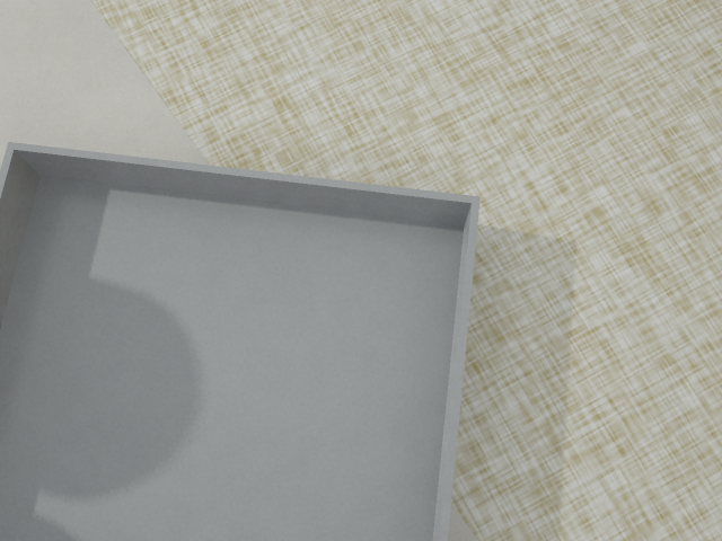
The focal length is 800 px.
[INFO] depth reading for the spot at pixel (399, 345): 0.31m
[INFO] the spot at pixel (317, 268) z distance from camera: 0.31m
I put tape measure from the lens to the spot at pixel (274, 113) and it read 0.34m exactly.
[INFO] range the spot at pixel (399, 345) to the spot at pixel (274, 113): 0.11m
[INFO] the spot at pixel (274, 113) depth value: 0.34m
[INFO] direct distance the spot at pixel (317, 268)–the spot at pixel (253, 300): 0.03m
